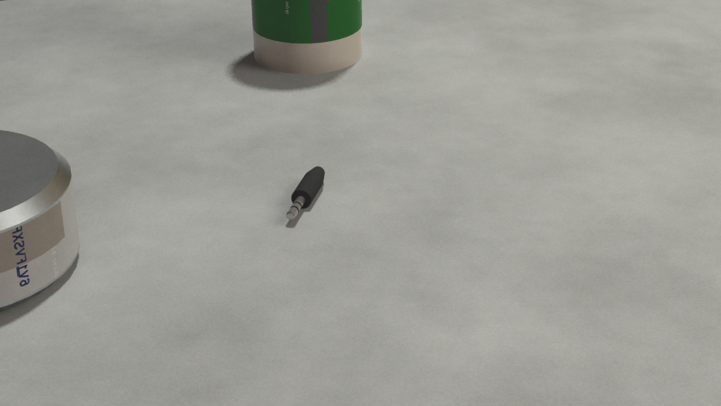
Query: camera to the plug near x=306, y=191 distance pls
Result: 0.507 m
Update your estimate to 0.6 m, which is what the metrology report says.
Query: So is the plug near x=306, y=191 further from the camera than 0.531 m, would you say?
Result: yes
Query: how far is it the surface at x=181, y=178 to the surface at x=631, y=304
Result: 0.221 m
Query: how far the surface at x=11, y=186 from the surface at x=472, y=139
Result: 0.235 m
